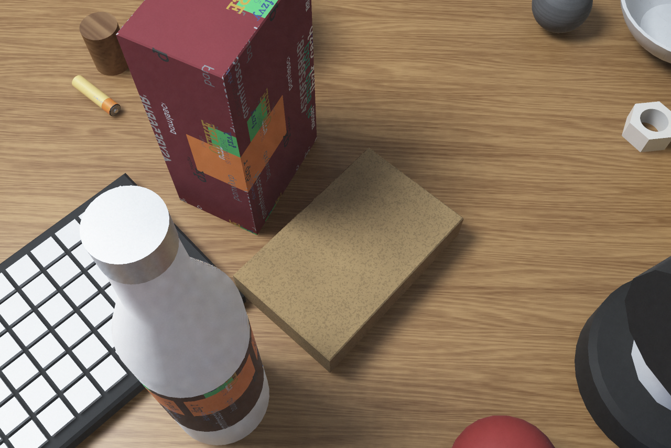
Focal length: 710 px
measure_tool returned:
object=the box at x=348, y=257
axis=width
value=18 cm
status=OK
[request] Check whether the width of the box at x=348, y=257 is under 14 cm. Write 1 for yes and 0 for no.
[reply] 0
